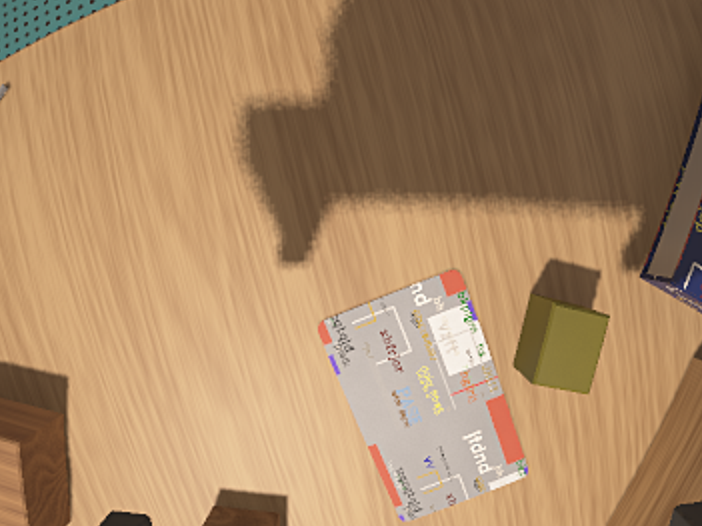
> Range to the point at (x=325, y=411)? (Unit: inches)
approximately 7.3 in
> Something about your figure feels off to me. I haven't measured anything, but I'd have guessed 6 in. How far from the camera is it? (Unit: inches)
approximately 7.3 in
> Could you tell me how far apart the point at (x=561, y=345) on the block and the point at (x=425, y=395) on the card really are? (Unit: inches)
approximately 2.1 in
